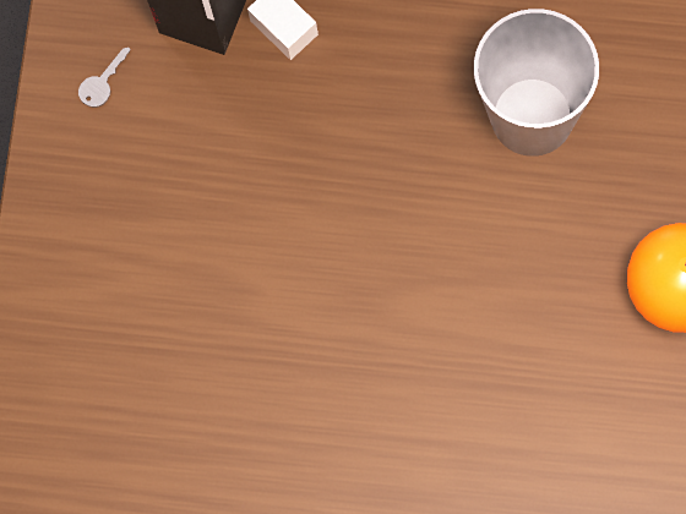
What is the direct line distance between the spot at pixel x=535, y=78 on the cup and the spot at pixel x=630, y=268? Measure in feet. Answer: 0.6 feet.
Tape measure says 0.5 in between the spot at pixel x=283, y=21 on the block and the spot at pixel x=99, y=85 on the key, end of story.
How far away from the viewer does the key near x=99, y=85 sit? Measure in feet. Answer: 6.1 feet.
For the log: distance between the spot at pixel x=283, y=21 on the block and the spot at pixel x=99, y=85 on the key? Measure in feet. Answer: That 0.5 in doesn't fit this picture. I'd estimate 0.5 feet.
